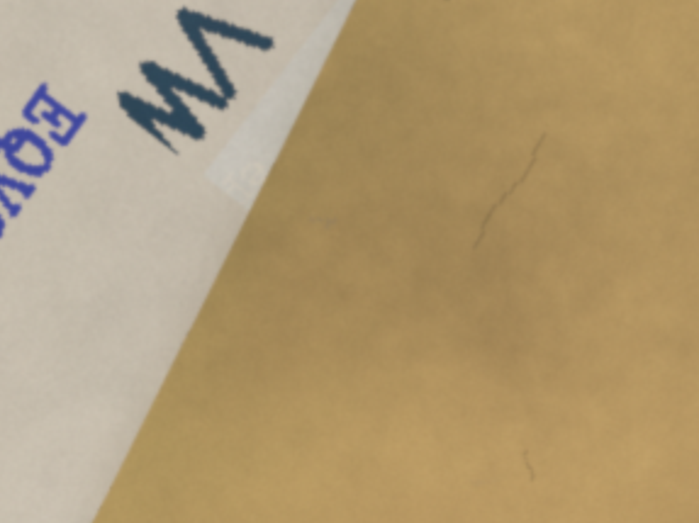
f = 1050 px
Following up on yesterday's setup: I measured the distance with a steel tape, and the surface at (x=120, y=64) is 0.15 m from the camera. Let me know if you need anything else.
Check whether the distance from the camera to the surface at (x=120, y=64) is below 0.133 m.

no

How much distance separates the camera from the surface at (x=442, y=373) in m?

approximately 0.161 m

